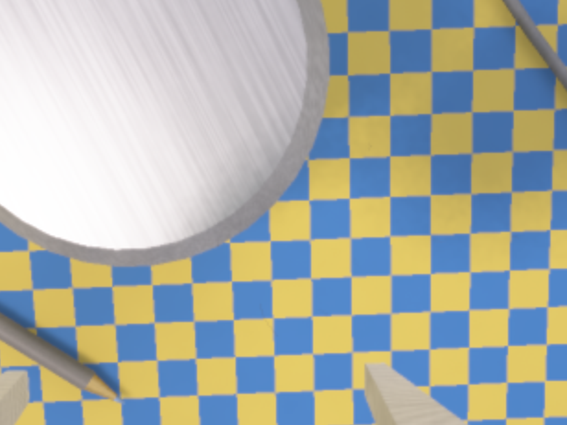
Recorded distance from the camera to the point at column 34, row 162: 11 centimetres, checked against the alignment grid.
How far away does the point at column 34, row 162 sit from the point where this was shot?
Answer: It's 11 centimetres away.
